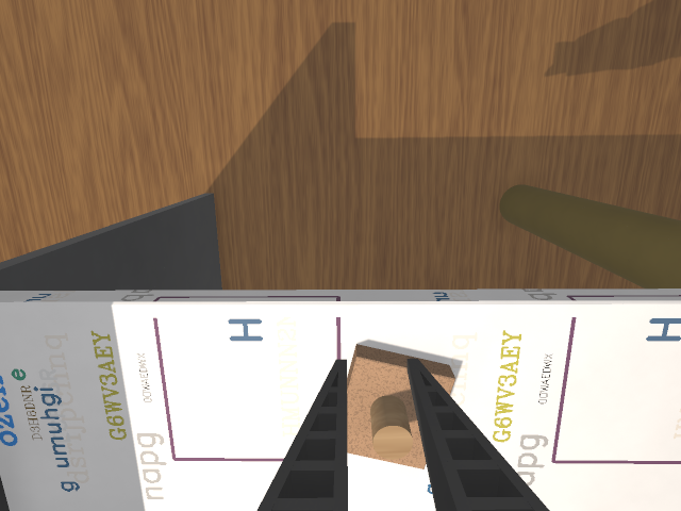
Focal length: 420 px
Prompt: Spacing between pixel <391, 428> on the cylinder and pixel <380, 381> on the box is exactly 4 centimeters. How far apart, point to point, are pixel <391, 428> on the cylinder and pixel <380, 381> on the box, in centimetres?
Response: 4 centimeters

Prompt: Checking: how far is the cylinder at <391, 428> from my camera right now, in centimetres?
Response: 29.5 centimeters

